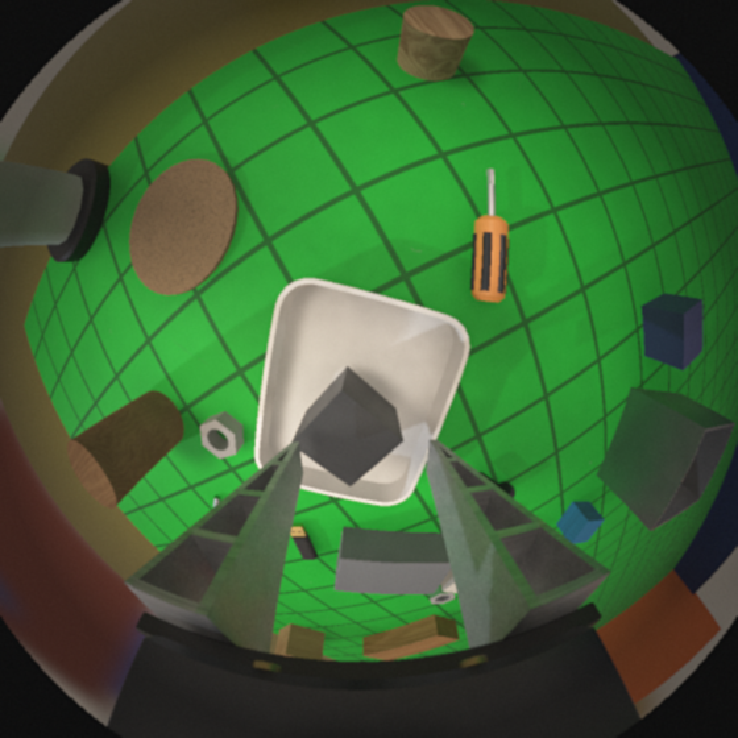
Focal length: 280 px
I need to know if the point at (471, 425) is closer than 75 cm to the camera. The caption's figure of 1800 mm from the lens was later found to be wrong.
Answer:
yep
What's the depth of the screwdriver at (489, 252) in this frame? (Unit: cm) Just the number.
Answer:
11.9
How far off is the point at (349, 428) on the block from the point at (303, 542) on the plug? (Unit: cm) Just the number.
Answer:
13.7
